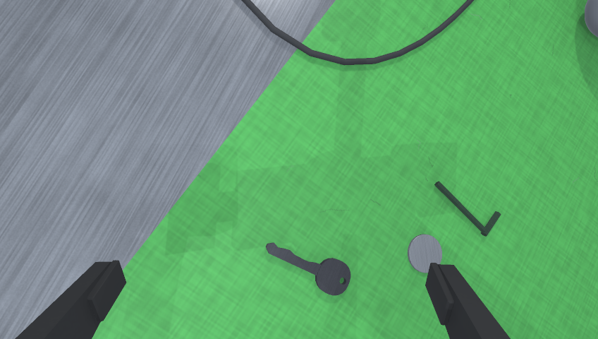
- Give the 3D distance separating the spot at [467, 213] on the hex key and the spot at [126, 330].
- 20.8 centimetres or so.
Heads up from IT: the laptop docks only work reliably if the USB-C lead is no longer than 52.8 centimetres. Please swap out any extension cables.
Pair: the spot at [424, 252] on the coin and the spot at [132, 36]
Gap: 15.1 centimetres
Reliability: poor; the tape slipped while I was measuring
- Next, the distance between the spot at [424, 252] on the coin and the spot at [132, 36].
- 21.2 centimetres or so.
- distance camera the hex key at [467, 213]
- It's roughly 22.1 centimetres from the lens.
